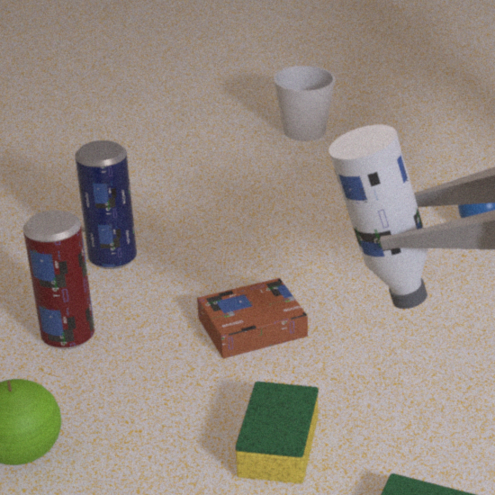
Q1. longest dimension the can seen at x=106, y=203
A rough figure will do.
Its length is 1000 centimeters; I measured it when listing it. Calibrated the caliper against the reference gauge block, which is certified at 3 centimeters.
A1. About 14 centimeters, going by the photo. Is 1000 centimeters a typo?

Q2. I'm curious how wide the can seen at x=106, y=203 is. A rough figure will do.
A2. ~5 centimeters

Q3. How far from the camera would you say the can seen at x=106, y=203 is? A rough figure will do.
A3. ~122 centimeters

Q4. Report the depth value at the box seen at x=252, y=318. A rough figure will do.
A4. ~116 centimeters

